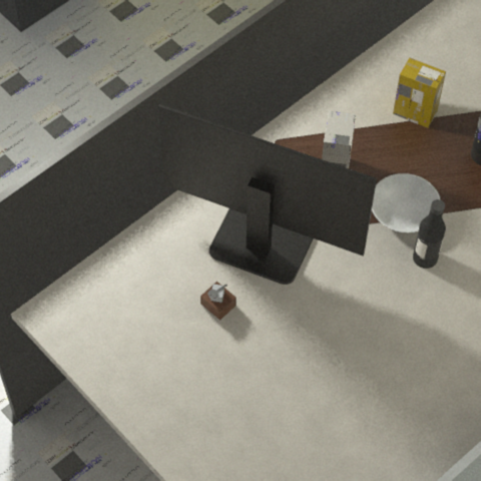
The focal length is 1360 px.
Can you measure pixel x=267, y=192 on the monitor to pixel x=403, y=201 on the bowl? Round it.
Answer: 46 cm
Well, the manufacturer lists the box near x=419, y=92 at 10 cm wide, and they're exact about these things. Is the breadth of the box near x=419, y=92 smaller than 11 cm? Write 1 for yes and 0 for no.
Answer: 1
